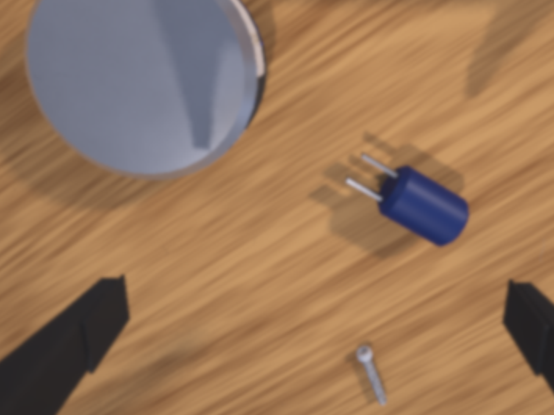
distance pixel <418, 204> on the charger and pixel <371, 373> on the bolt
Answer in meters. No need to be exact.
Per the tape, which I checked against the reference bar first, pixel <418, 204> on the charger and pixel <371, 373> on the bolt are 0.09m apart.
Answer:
0.09m
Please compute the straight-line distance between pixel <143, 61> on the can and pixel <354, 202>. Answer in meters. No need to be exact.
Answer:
roughly 0.09m
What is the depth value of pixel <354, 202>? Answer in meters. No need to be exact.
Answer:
roughly 0.17m
